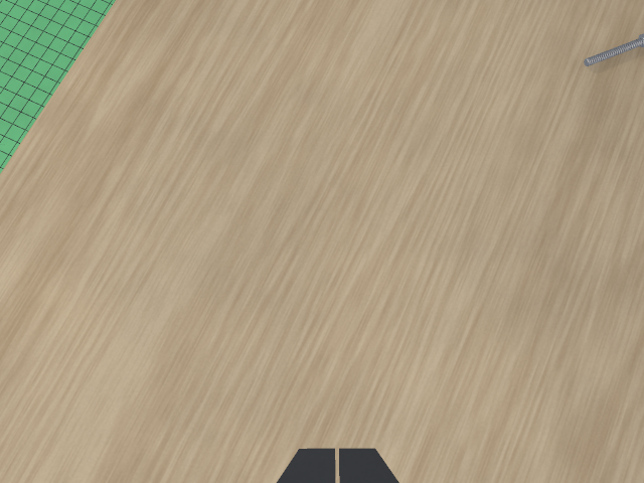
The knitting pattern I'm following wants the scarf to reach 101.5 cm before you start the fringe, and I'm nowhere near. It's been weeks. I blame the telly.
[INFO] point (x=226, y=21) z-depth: 22.3 cm
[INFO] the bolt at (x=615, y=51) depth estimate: 21.9 cm
